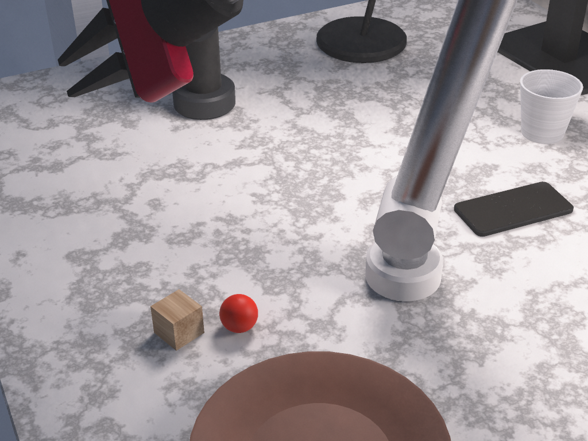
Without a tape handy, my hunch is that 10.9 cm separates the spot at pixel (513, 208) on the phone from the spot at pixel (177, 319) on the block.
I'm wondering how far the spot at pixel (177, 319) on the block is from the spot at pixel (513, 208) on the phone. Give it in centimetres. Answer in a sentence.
Between the spot at pixel (513, 208) on the phone and the spot at pixel (177, 319) on the block, the distance is 46.4 cm.
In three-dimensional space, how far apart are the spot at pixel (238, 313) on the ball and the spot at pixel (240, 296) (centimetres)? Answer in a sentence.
The 3D distance between the spot at pixel (238, 313) on the ball and the spot at pixel (240, 296) comes to 2.2 cm.
